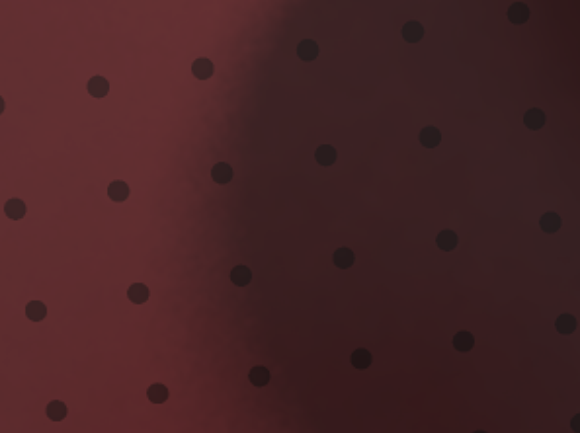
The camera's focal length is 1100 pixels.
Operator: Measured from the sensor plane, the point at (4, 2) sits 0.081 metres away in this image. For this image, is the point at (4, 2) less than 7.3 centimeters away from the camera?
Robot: No
